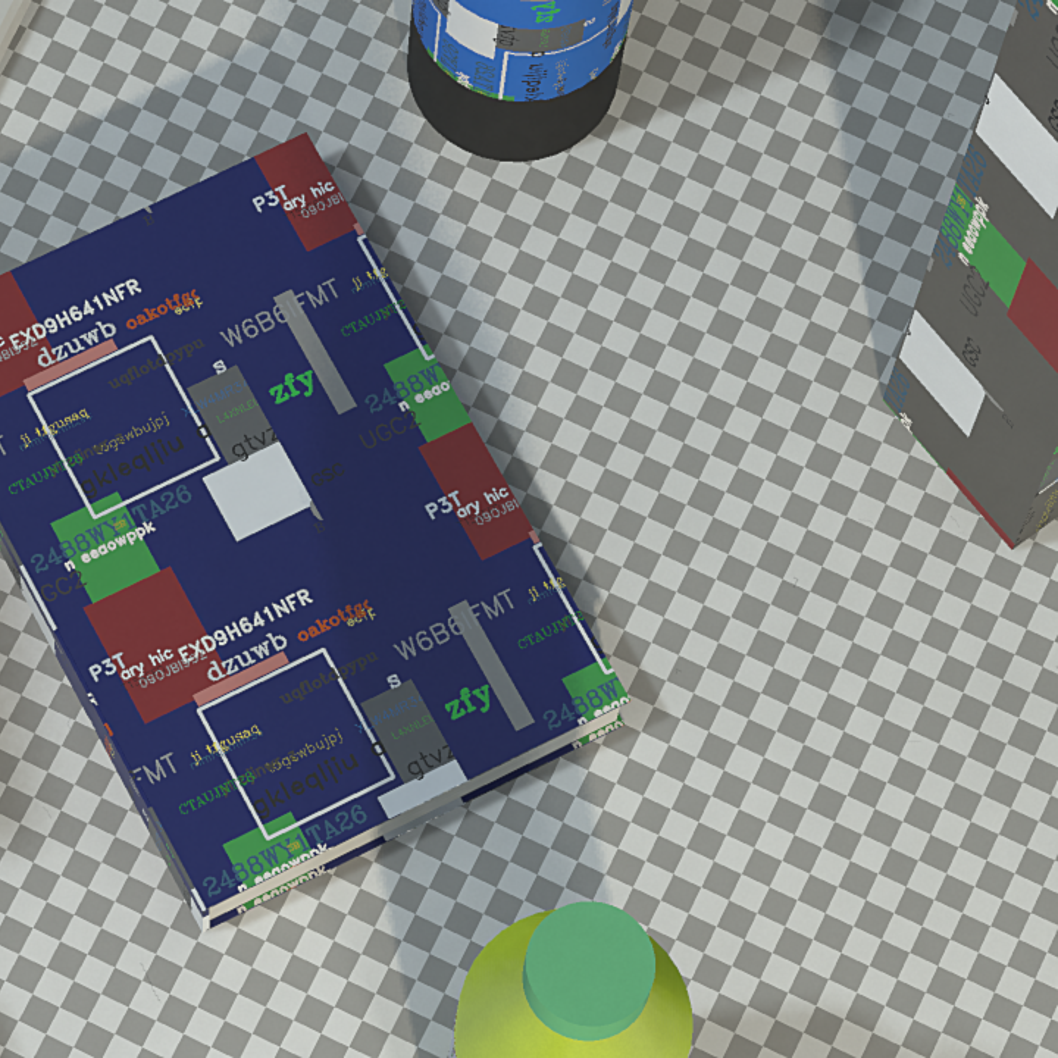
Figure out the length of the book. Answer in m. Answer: Around 0.187 m long.
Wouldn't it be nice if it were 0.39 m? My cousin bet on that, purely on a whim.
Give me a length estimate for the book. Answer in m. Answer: About 0.187 m, I think.
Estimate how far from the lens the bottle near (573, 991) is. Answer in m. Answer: The camera is 1.195 m from the bottle near (573, 991).
